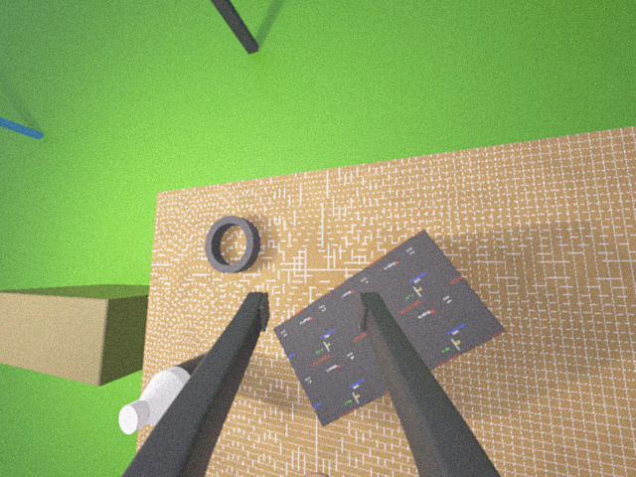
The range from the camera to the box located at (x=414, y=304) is 255 mm.
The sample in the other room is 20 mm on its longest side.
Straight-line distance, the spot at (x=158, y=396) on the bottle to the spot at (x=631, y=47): 1620 mm.
